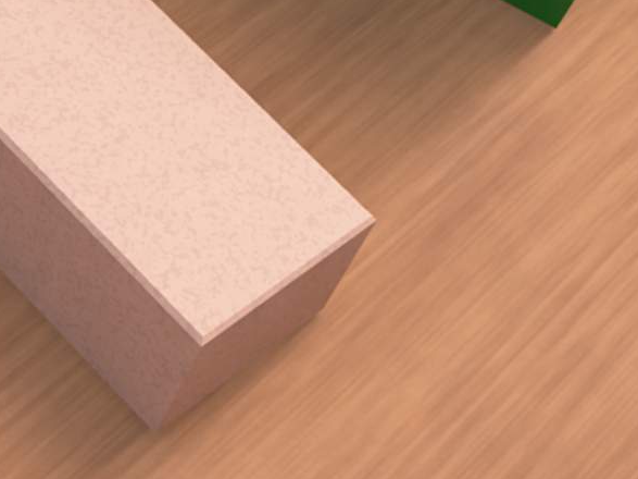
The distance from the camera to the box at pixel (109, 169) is 28.4 centimeters.
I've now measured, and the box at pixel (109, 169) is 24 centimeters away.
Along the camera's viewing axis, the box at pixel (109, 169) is 24 centimeters out.
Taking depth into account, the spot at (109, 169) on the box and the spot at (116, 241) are 1.1 centimeters apart.
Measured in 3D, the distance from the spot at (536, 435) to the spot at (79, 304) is 6.5 centimeters.
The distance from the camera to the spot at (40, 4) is 25.2 centimeters.
